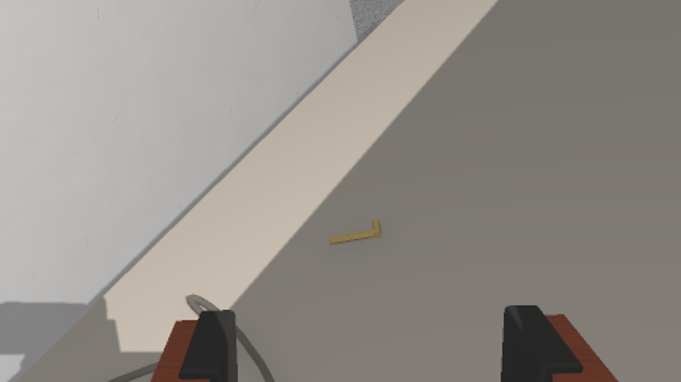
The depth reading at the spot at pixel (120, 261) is 99 cm.
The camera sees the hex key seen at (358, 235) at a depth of 52 cm.
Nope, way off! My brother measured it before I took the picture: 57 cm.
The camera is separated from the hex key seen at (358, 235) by 57 cm.
